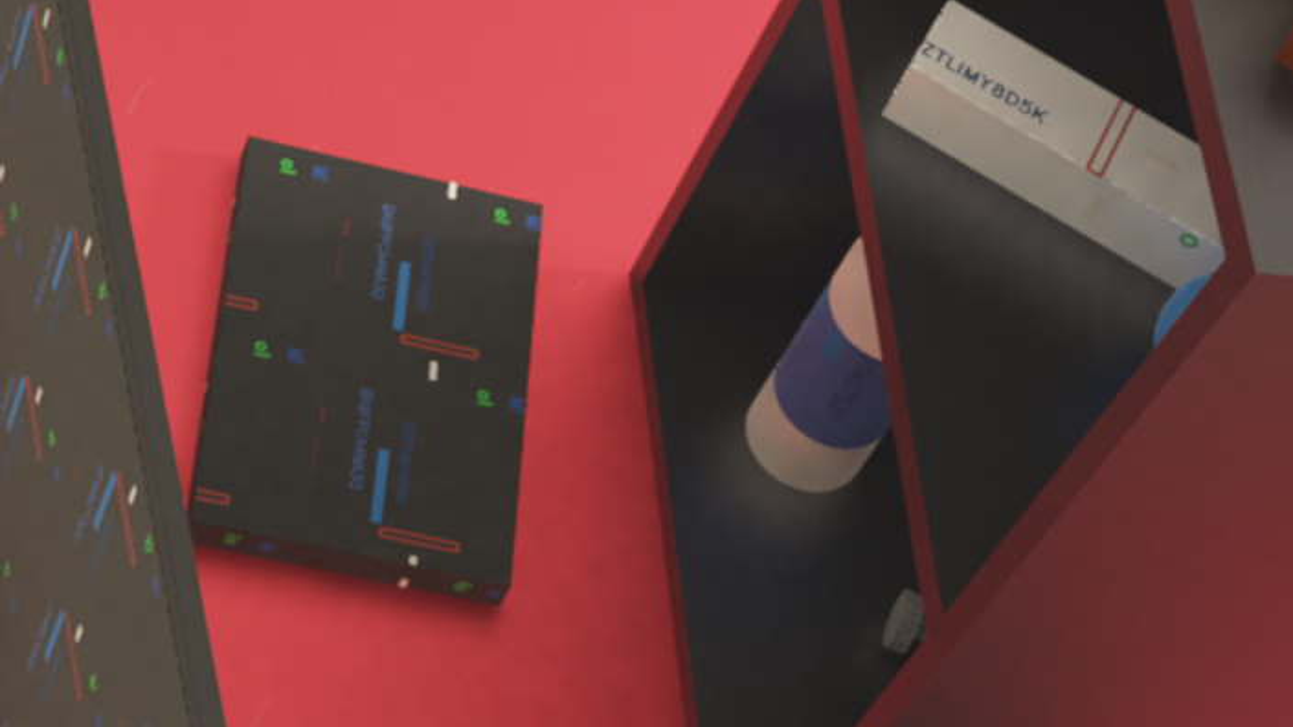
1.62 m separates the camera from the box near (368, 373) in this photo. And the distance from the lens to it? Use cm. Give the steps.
Distance = 162.0 cm (given)
There's nothing to calculate: the depth is 162.0 cm.
